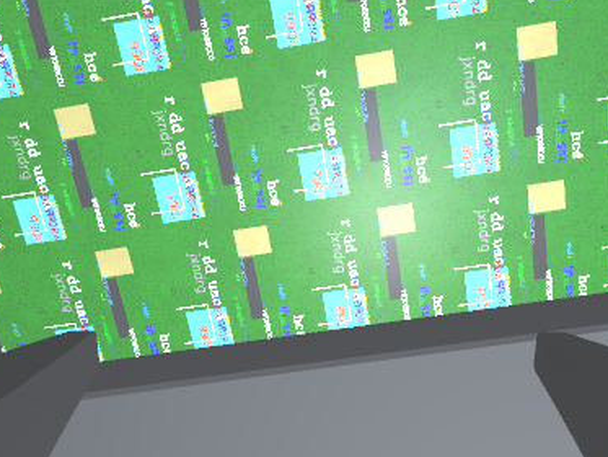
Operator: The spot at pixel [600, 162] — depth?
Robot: 0.846 metres
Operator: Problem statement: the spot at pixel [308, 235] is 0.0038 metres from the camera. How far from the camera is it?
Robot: It looks closer to 0.915 metres, so I'd double-check that 0.0038 metres.
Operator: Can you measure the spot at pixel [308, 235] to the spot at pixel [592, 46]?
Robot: 0.563 metres
